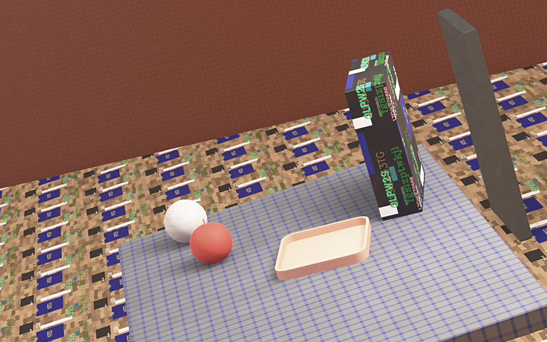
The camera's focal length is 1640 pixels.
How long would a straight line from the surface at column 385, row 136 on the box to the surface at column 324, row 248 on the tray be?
0.18 meters
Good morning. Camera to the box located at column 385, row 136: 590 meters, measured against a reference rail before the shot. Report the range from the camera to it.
It looks closer to 2.33 meters, so I'd double-check that 590 meters.
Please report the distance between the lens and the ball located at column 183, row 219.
2.5 meters
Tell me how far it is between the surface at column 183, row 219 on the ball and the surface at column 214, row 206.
2.23 meters
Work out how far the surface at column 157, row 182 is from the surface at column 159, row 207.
0.25 meters
